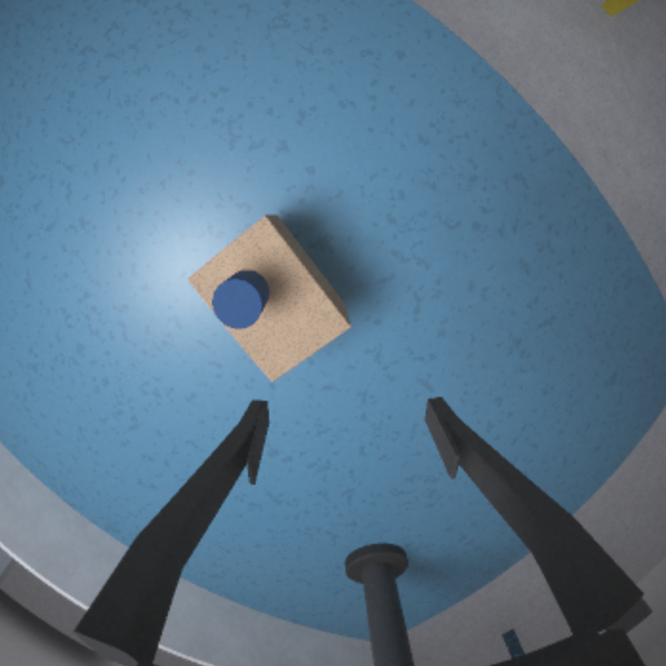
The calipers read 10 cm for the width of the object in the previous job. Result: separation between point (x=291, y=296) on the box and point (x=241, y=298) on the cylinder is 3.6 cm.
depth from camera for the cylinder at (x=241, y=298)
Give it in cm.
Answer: That's 16.6 cm.
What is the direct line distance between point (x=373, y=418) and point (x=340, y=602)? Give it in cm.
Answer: Straight line: 31 cm.
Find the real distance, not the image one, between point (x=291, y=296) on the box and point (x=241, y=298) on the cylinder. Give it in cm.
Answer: 3.6 cm
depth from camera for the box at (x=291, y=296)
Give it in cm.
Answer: 19.6 cm.
